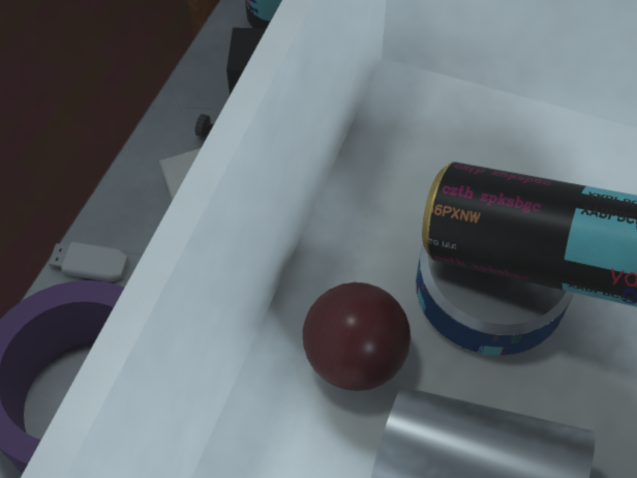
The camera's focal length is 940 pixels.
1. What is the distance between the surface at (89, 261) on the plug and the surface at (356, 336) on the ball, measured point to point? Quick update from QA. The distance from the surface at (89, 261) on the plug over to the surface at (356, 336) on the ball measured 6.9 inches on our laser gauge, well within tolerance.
6.9 inches
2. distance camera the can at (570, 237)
around 17.5 inches
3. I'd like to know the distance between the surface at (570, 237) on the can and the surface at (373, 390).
around 5.4 inches
